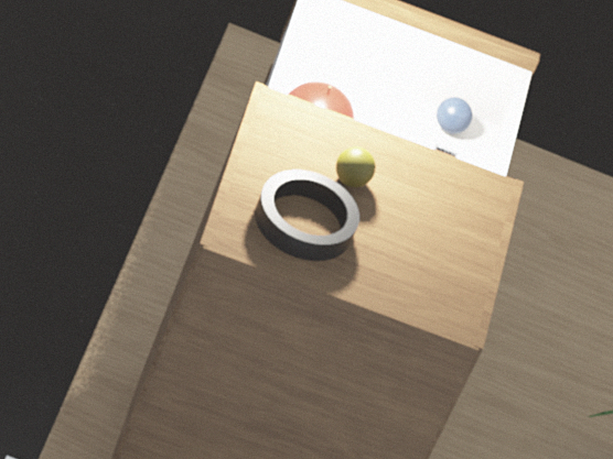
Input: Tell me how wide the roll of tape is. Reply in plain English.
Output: The roll of tape measures 0.1 metres across.
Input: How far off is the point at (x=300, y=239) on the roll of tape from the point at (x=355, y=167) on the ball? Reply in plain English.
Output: From the point at (x=355, y=167) on the ball to the point at (x=300, y=239) on the roll of tape it is 0.12 metres.
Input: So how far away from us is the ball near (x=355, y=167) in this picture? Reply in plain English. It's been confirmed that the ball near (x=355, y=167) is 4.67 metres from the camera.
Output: In camera coordinates, the ball near (x=355, y=167) has a depth of 4.67 metres.
